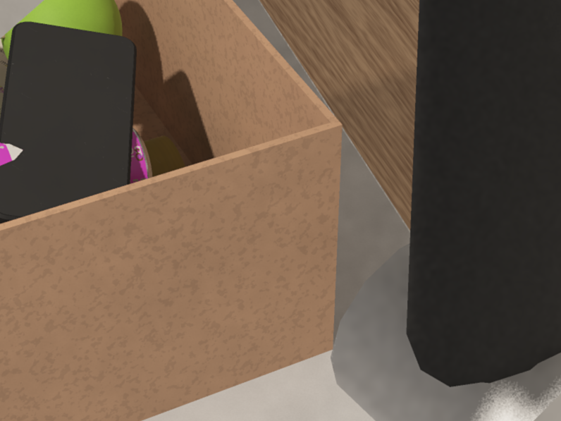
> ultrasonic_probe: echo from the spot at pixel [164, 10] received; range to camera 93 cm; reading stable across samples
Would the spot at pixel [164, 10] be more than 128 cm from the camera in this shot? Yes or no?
no
